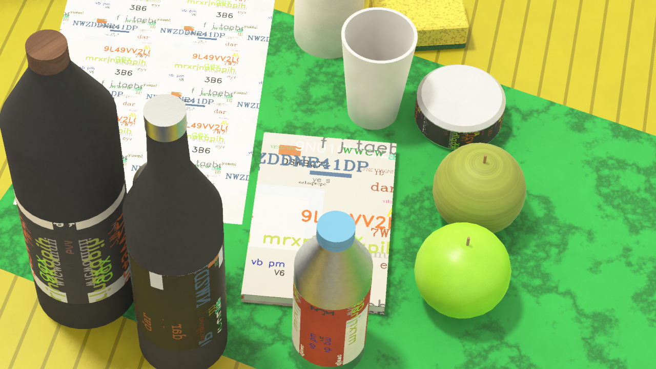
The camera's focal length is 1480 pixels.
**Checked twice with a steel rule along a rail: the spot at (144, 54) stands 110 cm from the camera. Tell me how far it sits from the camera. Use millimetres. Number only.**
1100

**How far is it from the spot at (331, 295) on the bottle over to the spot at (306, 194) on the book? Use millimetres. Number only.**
159

